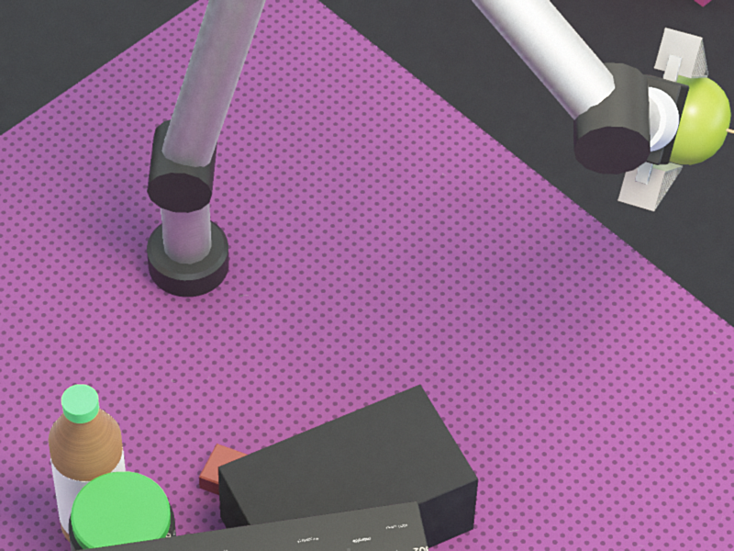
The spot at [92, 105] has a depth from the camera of 2.58 meters.
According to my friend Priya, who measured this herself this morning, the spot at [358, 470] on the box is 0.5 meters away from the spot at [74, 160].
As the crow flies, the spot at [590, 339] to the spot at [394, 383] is 0.19 meters.
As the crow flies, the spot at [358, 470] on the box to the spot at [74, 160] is 0.5 meters.
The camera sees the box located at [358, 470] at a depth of 2.22 meters.
